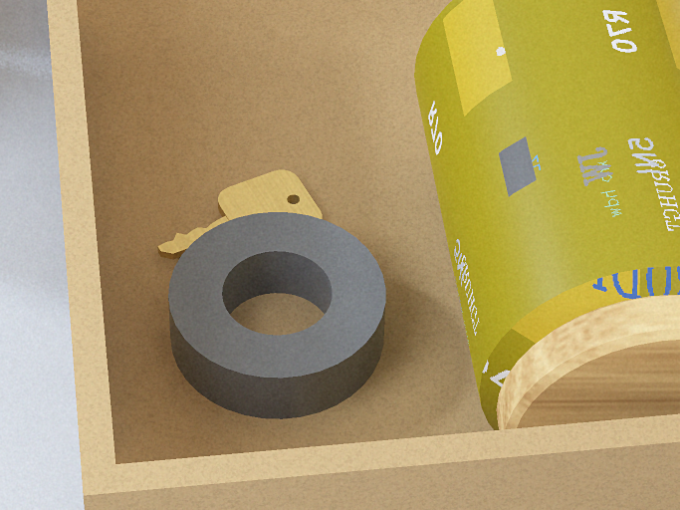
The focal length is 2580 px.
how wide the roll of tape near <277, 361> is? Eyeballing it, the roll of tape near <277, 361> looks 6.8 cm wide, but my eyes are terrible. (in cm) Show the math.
Distance ≈ 74.3 cm
Opposite edges: (169, 315), (384, 315)
Size in the image = 384 − 169 = 215 px
True size = distance × size in the image / focal length = 74.3 × 215 / 2580 = 6.2 cm
